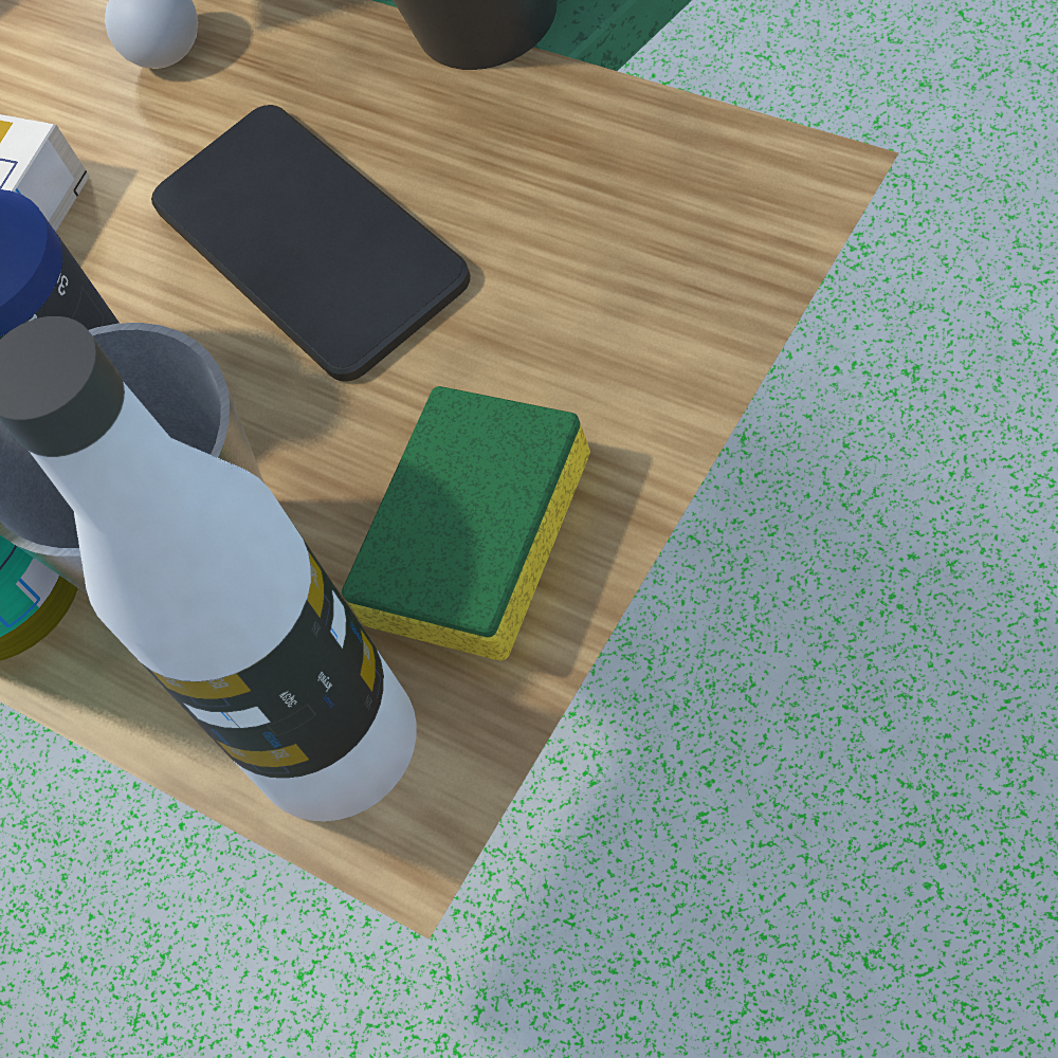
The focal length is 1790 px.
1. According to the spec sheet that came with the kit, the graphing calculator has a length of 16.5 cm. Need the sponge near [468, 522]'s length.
Looks like 9.3 cm.
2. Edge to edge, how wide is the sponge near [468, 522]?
Close to 6.2 cm.
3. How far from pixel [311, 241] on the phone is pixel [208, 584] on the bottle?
The distance is about 28 cm.
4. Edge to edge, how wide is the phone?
About 7.1 cm.
